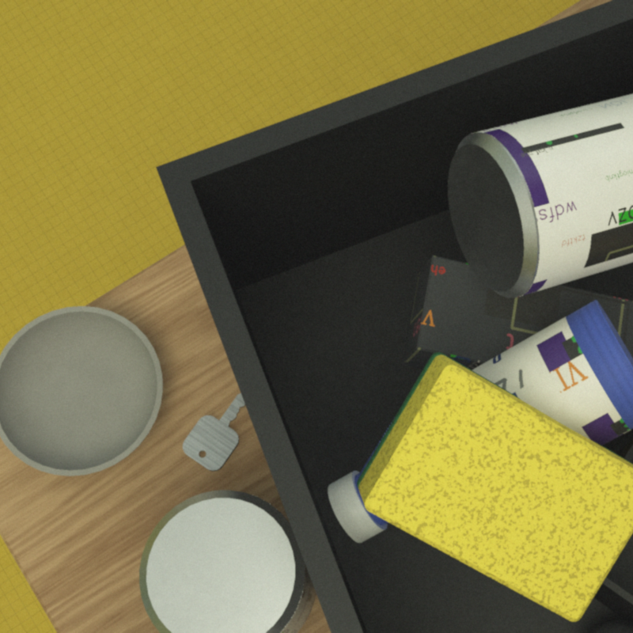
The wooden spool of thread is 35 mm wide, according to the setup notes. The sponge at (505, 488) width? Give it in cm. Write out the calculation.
Depth ≈ 48.2 cm
Opposite edges: (463, 562), (548, 415)
Span in the image = √((548 - 463)² + (562 - 415)²) = 170 px
Focal length ≈ 1210 px
True span = depth × span in the image / focal length = 48.2 × 170 / 1210 = 6.8 cm
